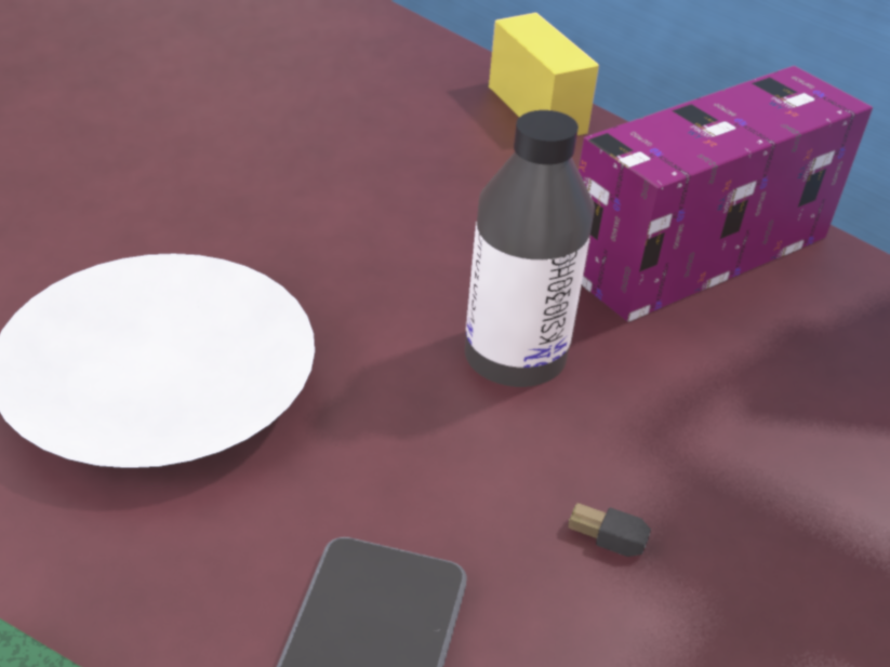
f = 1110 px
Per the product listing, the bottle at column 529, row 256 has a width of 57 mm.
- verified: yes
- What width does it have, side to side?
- 57 mm
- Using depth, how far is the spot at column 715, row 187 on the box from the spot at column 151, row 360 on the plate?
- roughly 332 mm
